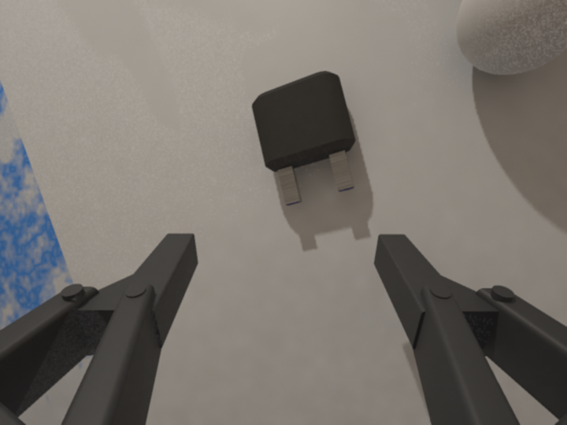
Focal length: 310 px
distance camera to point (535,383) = 7 centimeters.
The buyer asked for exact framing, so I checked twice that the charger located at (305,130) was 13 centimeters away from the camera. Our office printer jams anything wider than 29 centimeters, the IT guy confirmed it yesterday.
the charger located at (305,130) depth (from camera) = 13 centimeters.
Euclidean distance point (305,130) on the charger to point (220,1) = 9 centimeters.
